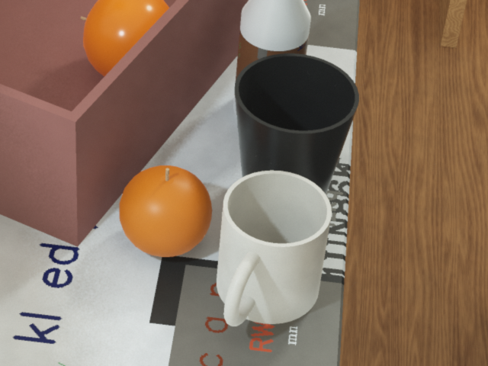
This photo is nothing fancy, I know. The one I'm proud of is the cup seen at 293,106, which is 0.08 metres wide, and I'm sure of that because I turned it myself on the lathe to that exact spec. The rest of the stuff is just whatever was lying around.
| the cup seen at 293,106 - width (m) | 0.08 |
